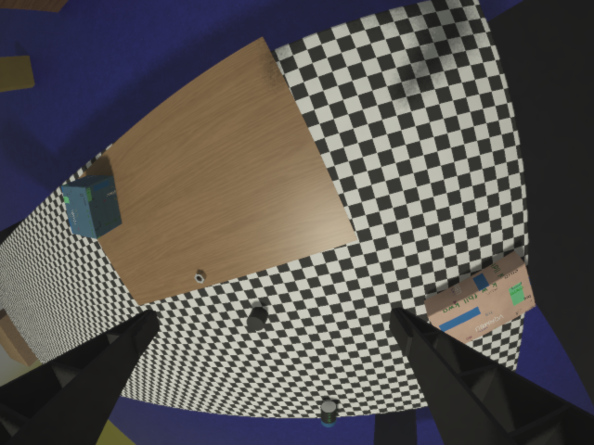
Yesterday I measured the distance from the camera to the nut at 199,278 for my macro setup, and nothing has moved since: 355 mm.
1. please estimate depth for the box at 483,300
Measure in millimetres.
256 mm.
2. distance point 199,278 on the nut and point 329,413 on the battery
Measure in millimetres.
285 mm.
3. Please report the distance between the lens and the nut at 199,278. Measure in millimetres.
355 mm.
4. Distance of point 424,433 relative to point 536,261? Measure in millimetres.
2089 mm.
